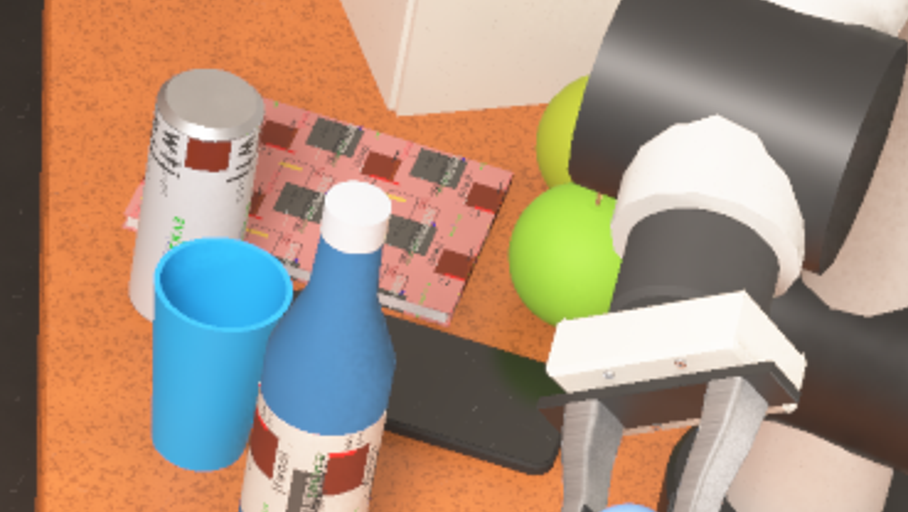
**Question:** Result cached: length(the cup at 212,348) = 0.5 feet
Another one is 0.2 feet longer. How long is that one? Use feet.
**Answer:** 0.7 feet

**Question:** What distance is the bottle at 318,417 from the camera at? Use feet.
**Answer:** 10.7 feet

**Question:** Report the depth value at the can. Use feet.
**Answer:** 11.3 feet

